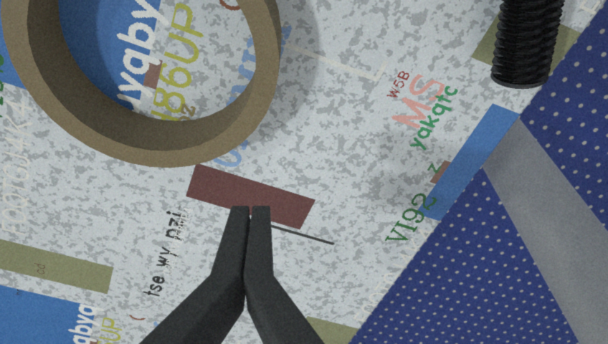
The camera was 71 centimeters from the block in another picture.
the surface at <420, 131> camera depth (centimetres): 20.4
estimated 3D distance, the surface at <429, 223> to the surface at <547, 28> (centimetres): 11.2
